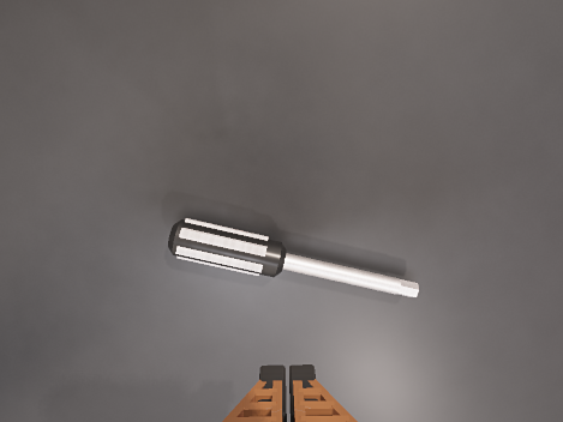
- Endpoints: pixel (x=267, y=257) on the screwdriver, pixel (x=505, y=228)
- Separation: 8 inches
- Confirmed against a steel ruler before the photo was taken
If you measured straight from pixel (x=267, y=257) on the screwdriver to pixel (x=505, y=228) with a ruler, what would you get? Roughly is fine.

8 inches

